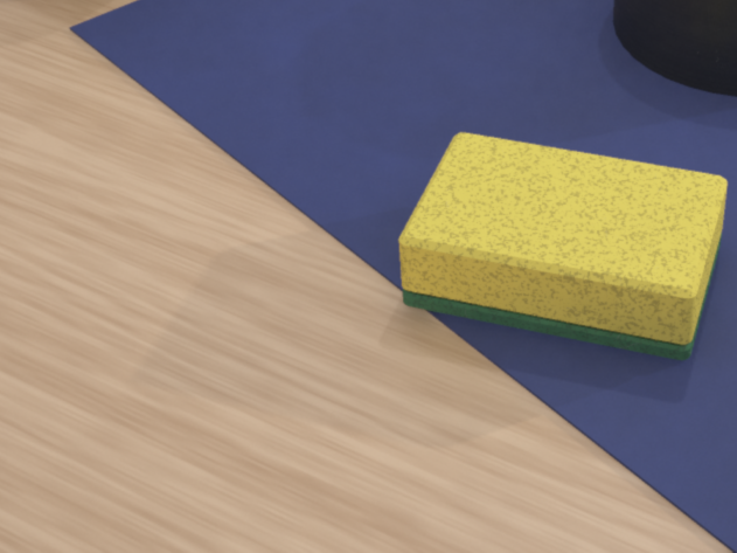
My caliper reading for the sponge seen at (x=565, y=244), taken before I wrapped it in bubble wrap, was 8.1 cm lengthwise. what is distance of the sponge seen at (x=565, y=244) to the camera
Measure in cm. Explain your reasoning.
Actual size = 8.1 cm (your figure)
Edges: (414, 211), (713, 270)
Size in the image = sqrt((713 - 414)^2 + (270 - 211)^2) = 305 px
Focal length: about 1450 px
Depth = focal length * actual size / size in the image = 1450 * 8.1 / 305 = 38.5 cm
